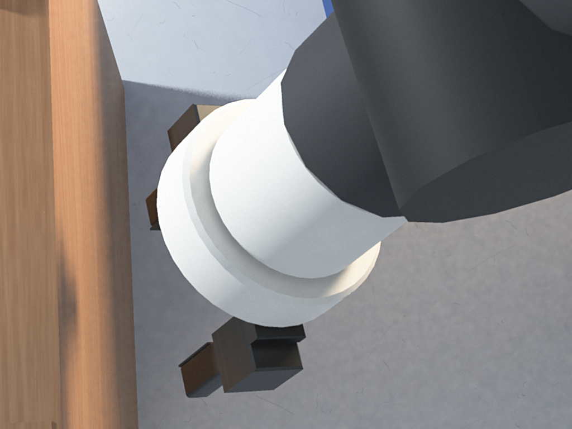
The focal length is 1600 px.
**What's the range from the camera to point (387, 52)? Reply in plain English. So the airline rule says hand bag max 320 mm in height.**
Point (387, 52) is at a depth of 452 mm.

